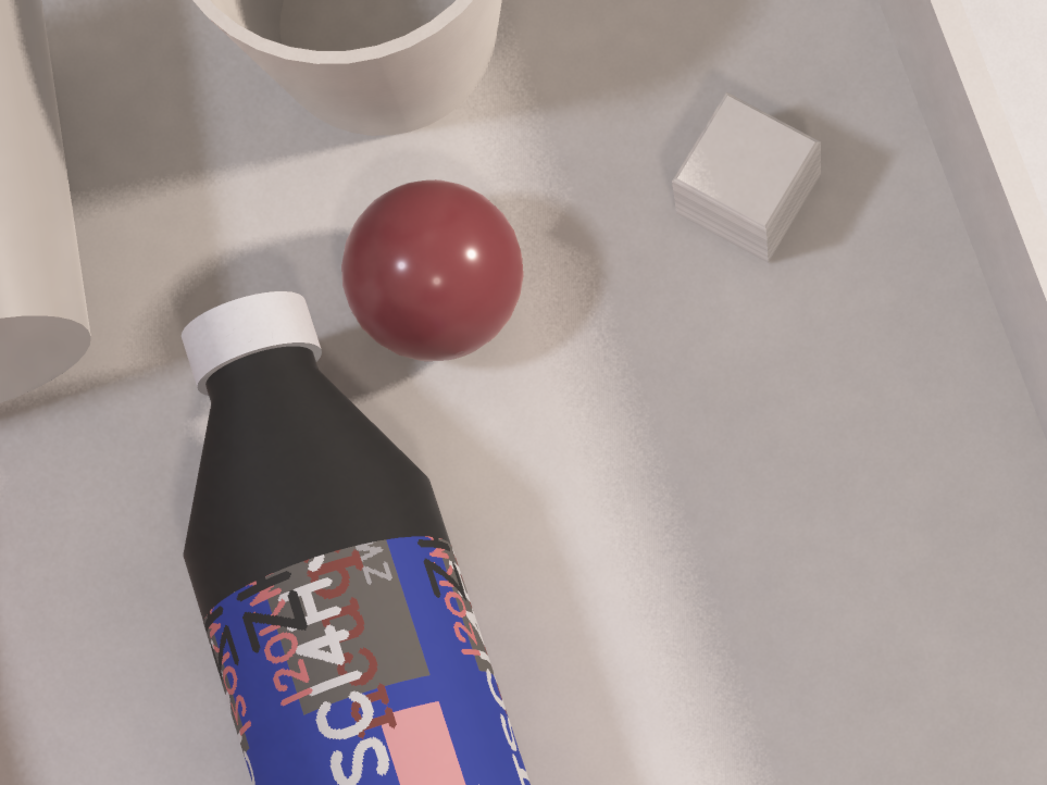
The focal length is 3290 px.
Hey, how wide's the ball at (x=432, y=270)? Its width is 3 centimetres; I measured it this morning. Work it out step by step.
Actual size = 3.0 cm (from the question)
No estimate is needed, so the answer is 3.0 cm.
